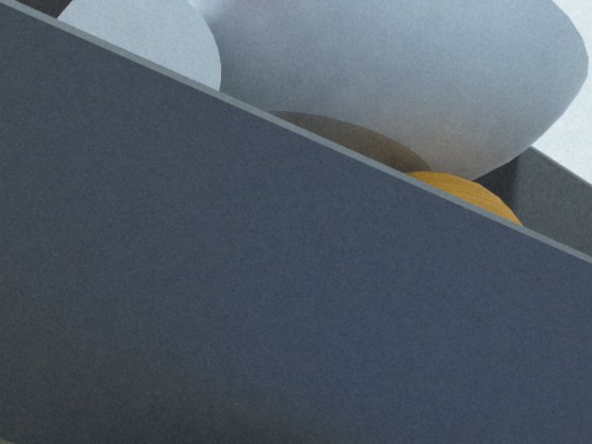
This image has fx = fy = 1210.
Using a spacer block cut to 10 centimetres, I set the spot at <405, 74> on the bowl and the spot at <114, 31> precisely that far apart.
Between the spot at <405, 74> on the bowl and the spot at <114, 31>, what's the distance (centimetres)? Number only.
10
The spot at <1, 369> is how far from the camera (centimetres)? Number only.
28.5
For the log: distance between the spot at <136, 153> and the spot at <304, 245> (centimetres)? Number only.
4.7
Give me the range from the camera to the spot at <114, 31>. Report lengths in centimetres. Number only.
40.9
